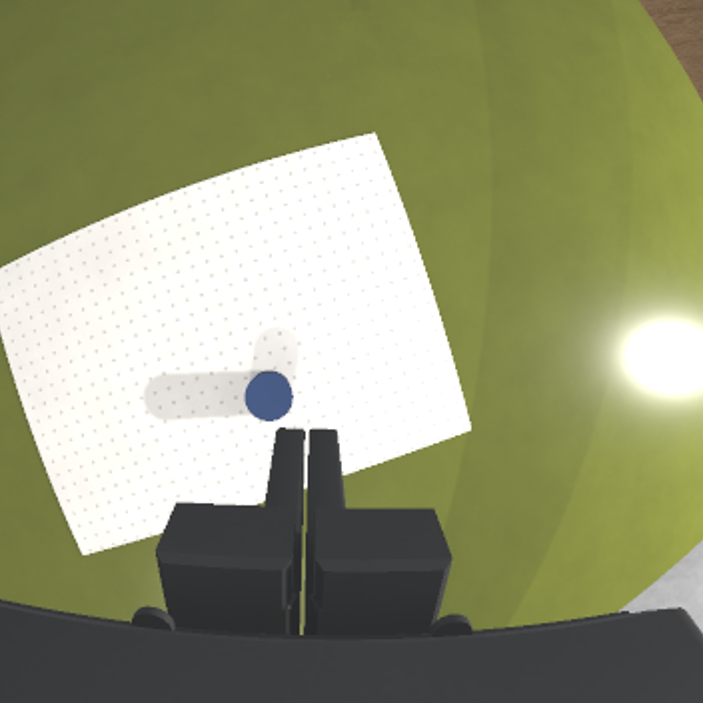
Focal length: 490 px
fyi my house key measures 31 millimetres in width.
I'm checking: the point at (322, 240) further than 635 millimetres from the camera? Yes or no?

No.

